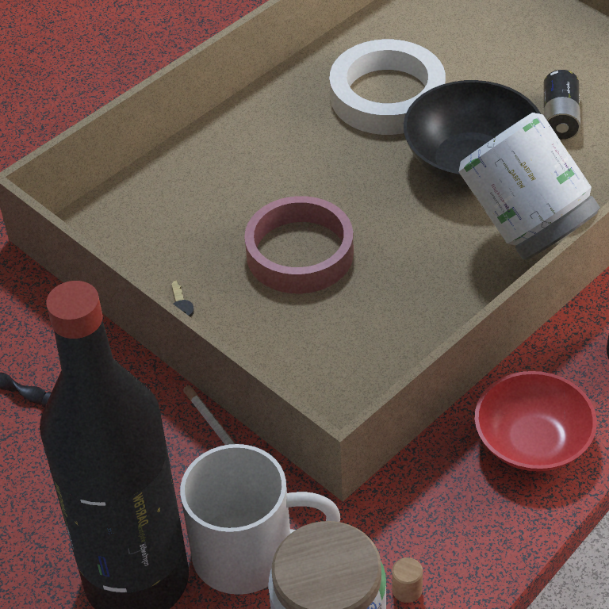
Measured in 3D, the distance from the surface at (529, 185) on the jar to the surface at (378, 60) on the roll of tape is 0.3 meters.
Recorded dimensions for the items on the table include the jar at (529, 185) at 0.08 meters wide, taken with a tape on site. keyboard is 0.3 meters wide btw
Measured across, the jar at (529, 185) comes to 0.08 meters.
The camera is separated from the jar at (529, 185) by 1.22 meters.
